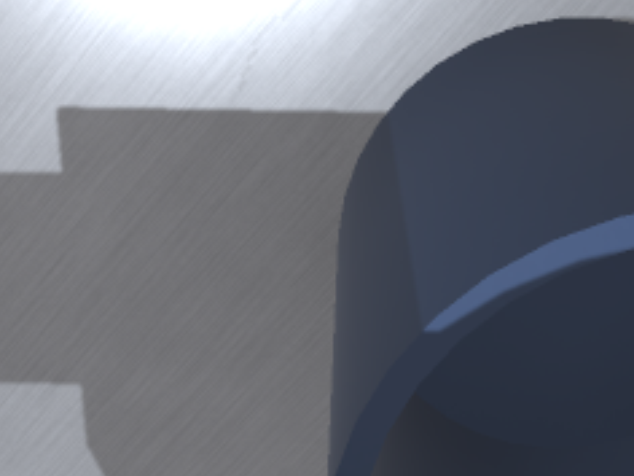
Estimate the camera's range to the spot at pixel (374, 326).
12.2 cm
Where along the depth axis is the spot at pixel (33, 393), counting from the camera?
19.8 cm
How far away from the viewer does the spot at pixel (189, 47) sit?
17.8 cm
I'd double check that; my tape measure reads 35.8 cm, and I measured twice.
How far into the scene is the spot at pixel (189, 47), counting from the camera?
35.8 cm
